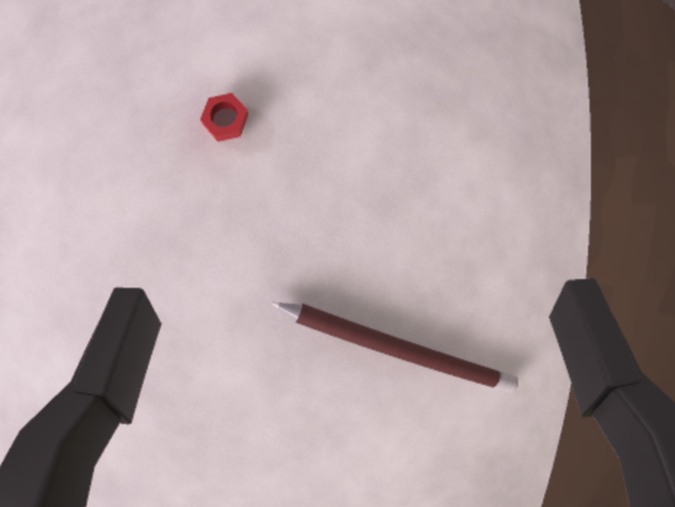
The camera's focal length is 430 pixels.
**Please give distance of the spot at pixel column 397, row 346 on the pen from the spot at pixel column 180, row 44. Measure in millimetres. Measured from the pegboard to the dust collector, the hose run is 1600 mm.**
182 mm

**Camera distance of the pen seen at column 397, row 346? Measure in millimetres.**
195 mm

